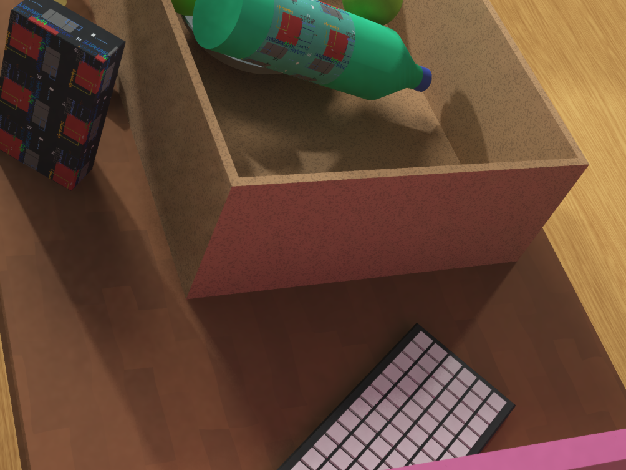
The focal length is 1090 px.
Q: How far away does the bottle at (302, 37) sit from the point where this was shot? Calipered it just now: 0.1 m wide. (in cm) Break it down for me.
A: Real size = 10.0 cm (given)
Edge pixels: (301, 78), (325, 3)
Size in pixels = sqrt((325 - 301)^2 + (78 - 3)^2) = 79 px
Distance = focal length * real size / size in pixels = 1090 * 10.0 / 79 = 138.0 cm
